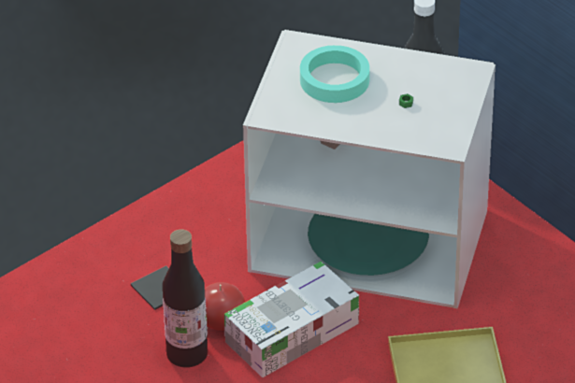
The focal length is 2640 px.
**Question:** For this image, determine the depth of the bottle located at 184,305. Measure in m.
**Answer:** The camera is 3.7 m from the bottle located at 184,305.

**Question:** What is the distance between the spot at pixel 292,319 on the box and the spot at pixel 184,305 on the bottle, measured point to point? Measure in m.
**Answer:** They're about 0.17 m apart.

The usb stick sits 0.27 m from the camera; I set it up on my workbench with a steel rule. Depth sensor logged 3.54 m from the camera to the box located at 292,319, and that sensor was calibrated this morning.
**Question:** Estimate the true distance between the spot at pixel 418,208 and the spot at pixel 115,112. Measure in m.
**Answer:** It comes to 1.46 m.

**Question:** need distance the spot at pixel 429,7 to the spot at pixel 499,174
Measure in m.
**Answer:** 0.62 m

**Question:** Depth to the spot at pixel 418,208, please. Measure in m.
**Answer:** The depth is 3.58 m.

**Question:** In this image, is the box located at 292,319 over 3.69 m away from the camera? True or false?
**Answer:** False

